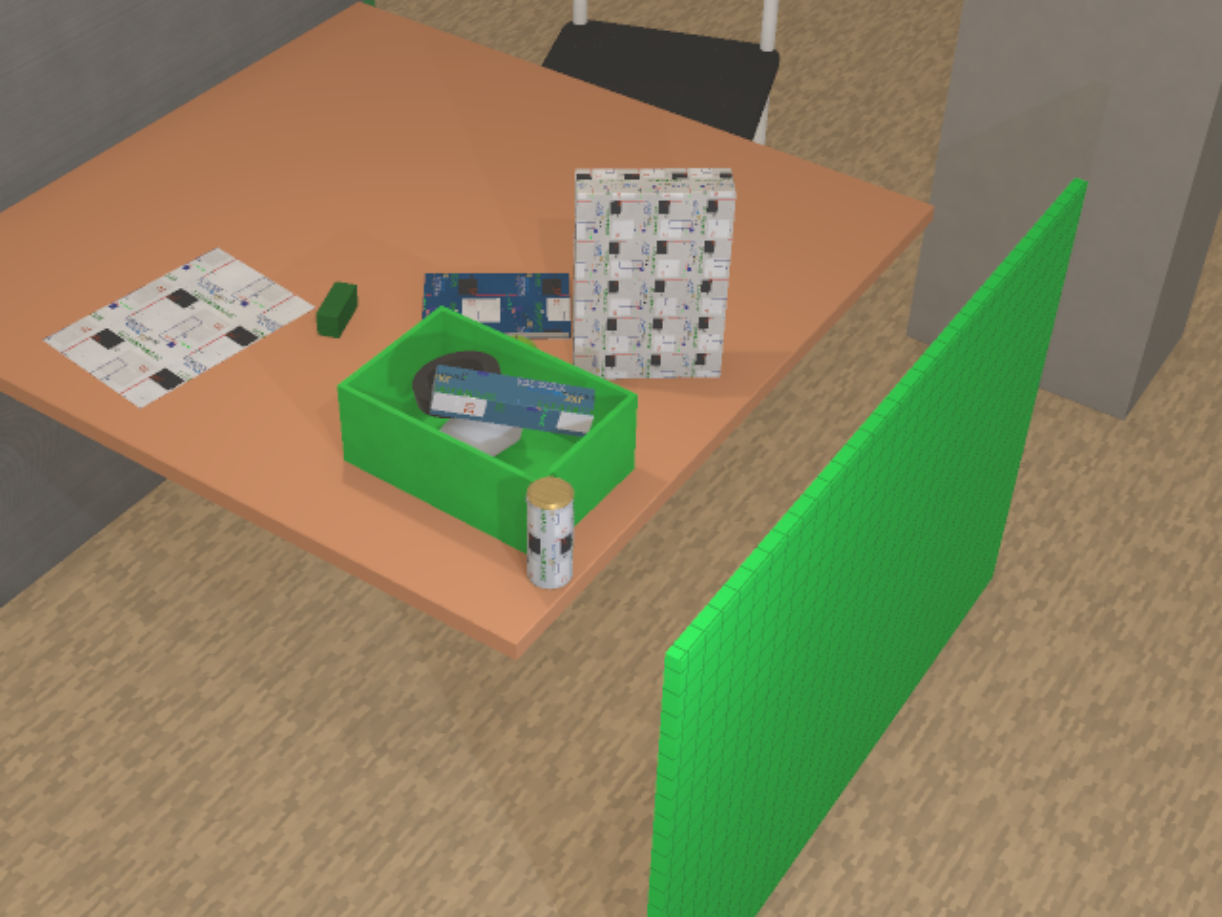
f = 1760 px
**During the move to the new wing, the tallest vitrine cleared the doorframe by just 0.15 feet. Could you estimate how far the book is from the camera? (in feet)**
7.9 feet.

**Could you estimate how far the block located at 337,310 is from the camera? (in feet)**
7.7 feet.

